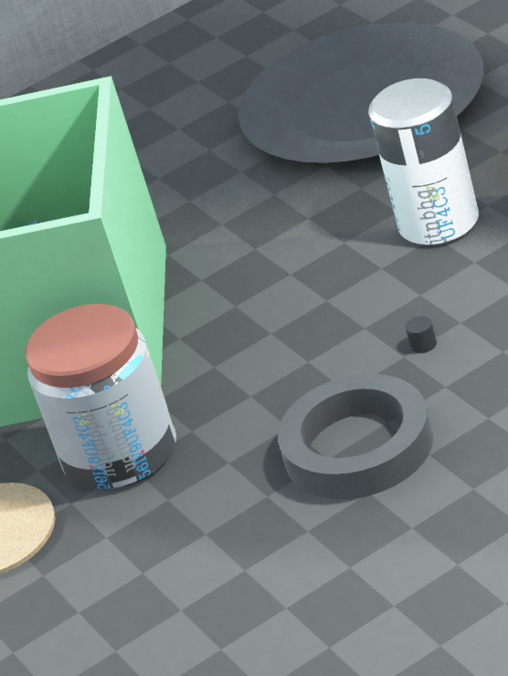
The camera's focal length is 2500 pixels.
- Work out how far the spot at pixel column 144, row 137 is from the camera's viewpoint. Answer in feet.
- 7.3 feet
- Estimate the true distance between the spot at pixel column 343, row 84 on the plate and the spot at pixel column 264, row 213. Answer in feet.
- 0.6 feet
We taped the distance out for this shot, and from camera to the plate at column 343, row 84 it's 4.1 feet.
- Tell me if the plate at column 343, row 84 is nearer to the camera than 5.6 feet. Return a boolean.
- true
